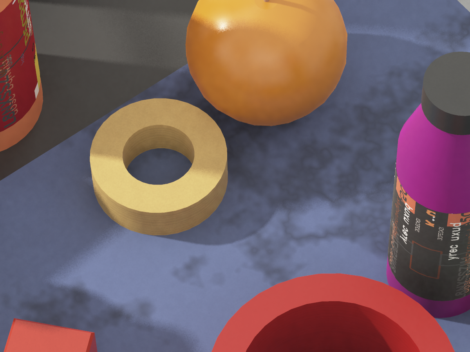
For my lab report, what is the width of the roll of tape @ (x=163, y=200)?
2.4 inches
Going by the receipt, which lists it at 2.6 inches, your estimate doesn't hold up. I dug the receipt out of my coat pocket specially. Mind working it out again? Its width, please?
2.6 inches
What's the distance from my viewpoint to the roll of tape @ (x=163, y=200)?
40.1 inches
